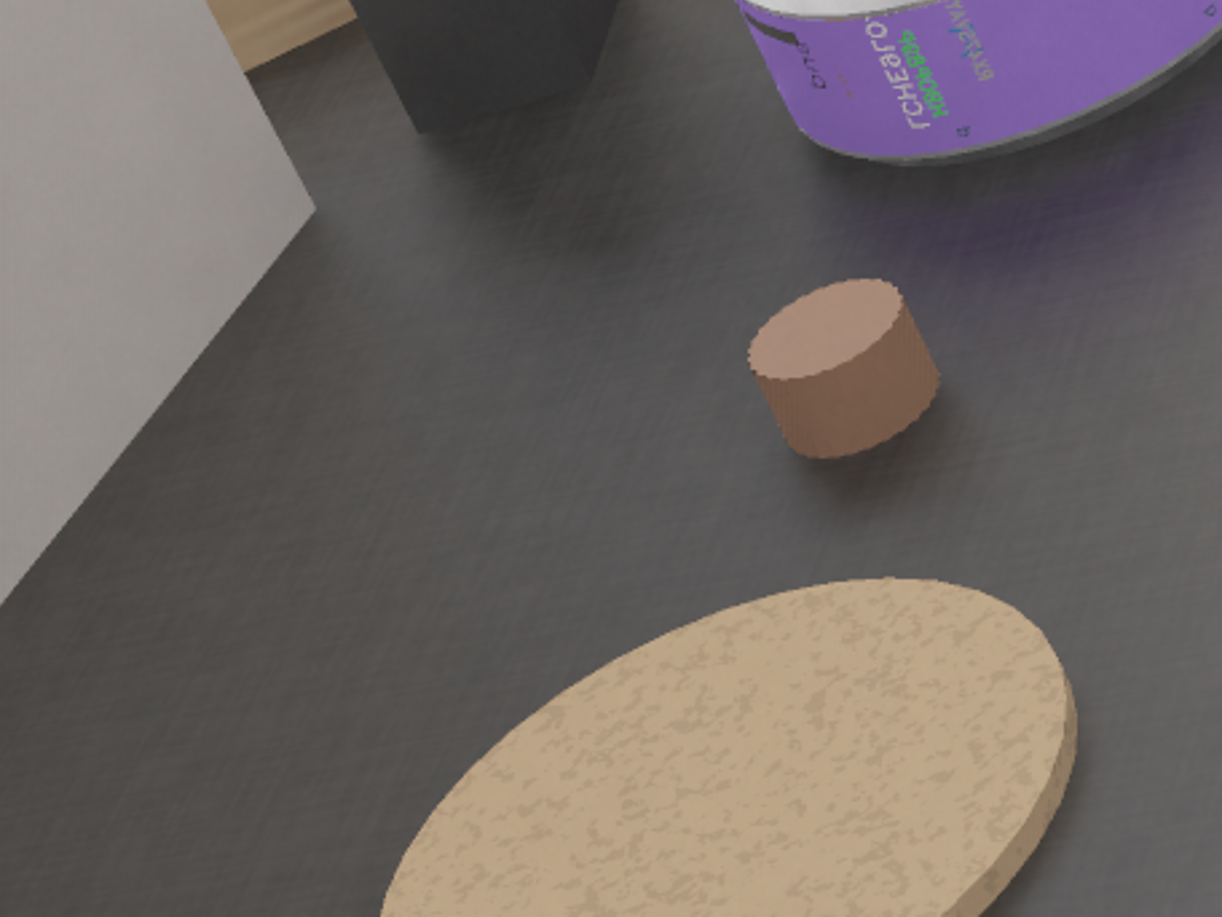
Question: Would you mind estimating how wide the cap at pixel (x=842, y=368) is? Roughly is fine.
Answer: About 1 inch

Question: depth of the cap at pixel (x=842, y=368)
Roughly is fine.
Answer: About 30 inches

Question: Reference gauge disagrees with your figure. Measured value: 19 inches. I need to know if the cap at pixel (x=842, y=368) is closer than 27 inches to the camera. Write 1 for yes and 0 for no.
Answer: 1

